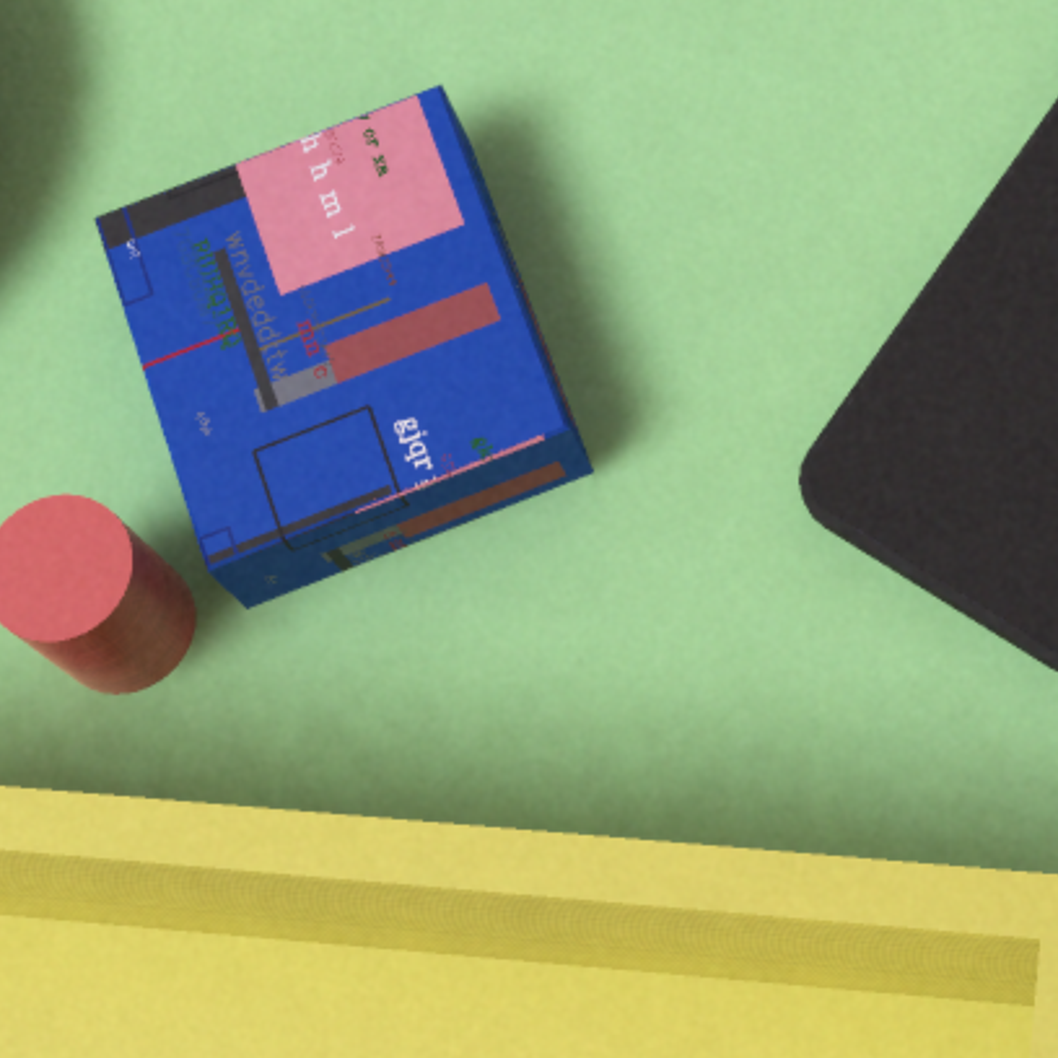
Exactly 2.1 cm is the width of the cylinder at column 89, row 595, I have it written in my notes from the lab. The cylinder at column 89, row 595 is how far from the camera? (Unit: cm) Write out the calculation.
True span = 2.1 cm (your figure)
Endpoints: (45, 654), (134, 535)
Span in pixels = sqrt((134 - 45)^2 + (654 - 535)^2) = 149 px
Focal length ≈ 2920 px
Distance from the camera = focal length * true span / span in pixels = 2920 * 2.1 / 149 = 41.2 cm
